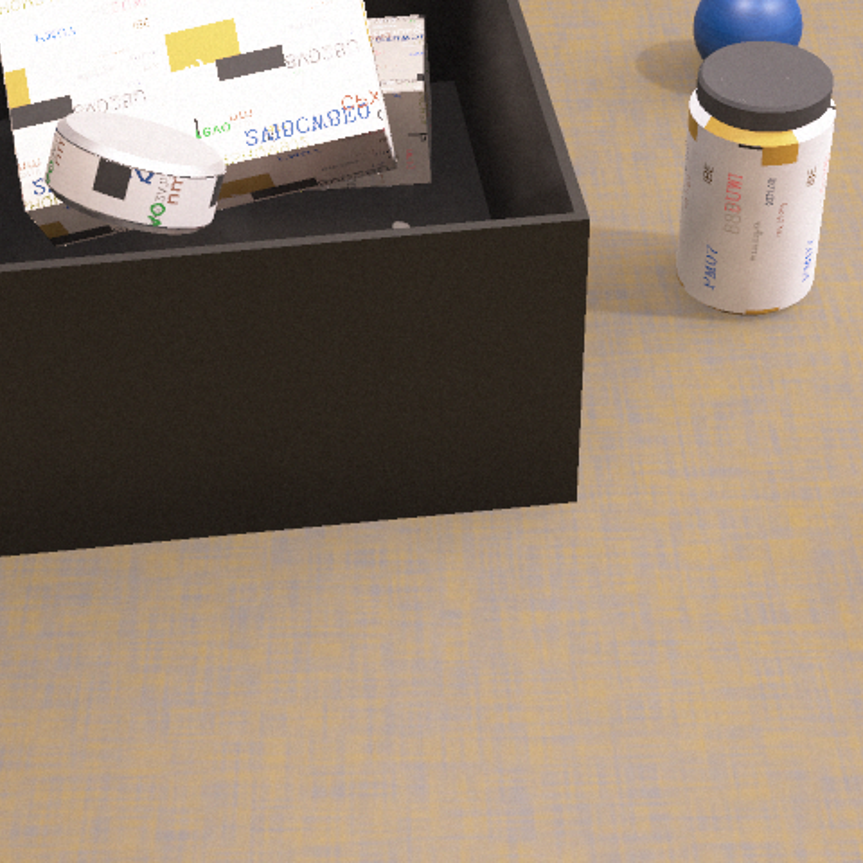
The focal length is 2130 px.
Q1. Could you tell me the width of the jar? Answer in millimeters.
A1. Approximately 72 millimetres.

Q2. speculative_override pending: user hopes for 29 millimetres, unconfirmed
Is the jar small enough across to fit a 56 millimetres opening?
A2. No.

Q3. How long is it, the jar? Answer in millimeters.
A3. Approximately 143 millimetres.

